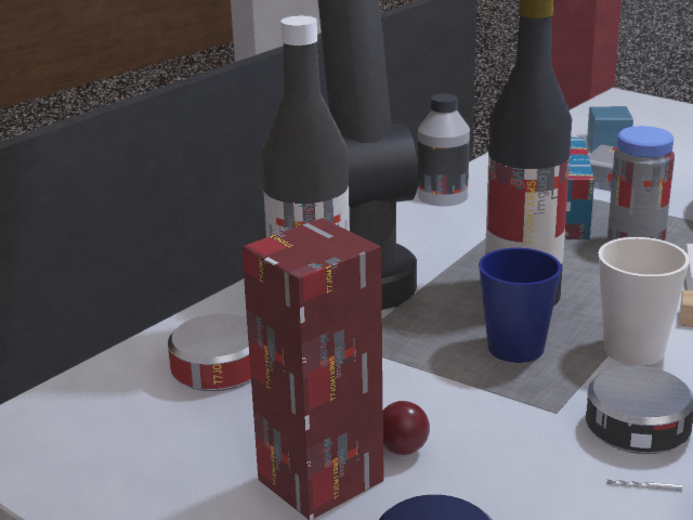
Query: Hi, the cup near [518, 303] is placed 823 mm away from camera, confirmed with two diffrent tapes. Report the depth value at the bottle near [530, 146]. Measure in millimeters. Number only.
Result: 857
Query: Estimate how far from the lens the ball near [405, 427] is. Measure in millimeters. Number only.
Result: 736
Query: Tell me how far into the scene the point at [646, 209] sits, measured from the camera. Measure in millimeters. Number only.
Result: 966
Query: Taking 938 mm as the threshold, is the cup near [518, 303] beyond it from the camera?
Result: no
